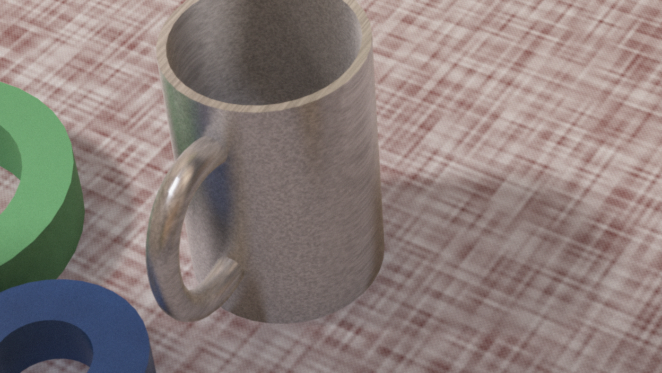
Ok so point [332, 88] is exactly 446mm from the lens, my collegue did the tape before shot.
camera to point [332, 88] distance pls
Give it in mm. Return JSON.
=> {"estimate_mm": 446}
